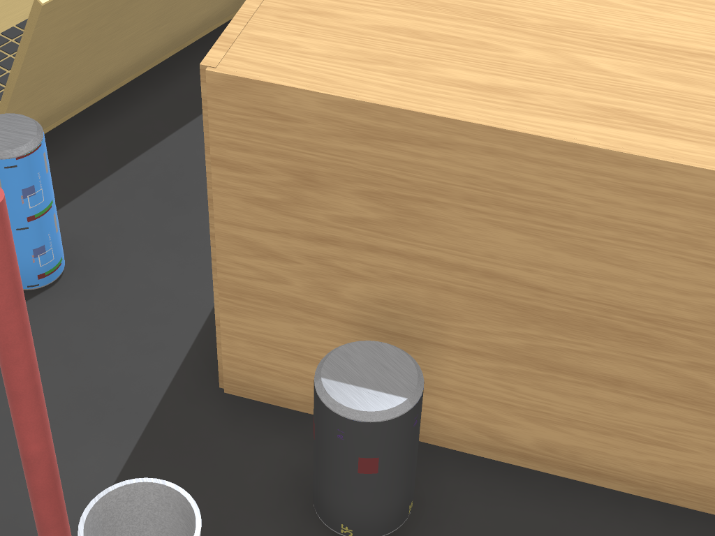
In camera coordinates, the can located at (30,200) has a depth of 0.937 m.
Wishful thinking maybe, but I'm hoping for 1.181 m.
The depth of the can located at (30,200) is 0.937 m.
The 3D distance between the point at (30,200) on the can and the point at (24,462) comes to 0.267 m.
